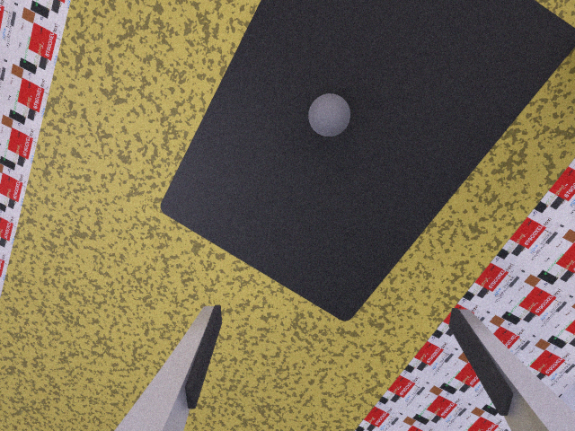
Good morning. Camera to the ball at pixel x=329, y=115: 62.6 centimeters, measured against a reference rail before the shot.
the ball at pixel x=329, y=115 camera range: 62.6 centimeters
